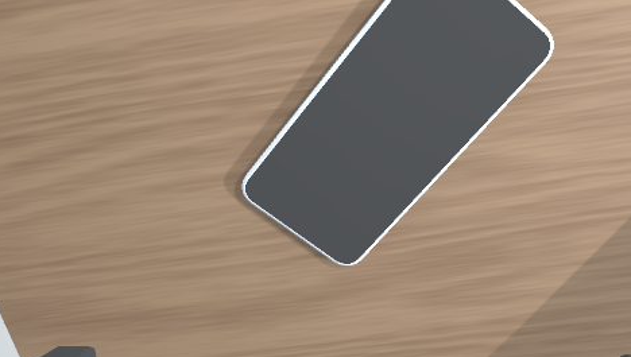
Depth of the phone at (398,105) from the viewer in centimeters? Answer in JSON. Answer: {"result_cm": 26.9}
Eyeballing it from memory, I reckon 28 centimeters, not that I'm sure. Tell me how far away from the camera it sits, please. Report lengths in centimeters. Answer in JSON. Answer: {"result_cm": 26.9}
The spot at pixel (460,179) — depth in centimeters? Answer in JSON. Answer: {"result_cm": 28.9}
